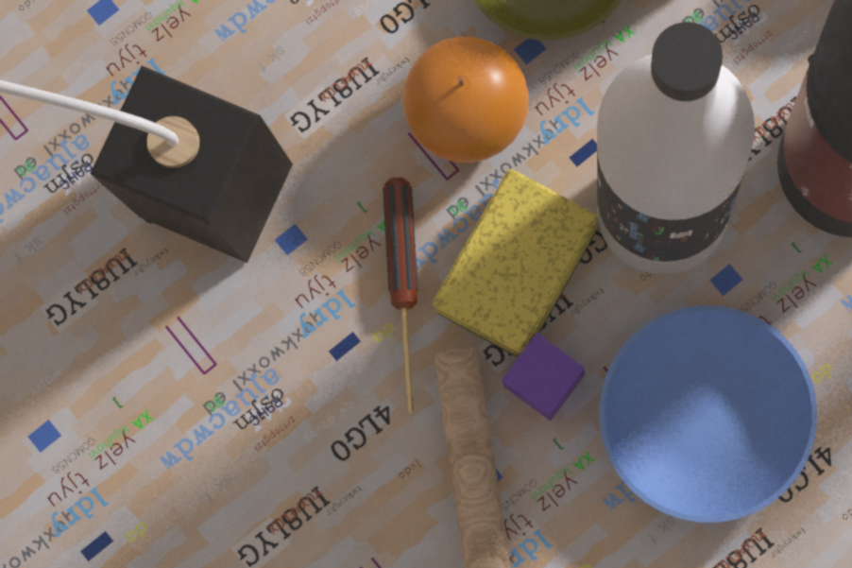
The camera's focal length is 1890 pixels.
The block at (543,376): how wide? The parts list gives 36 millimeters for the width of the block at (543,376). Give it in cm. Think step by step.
Real size ≈ 3.6 cm (given)
So the width is 3.6 cm.
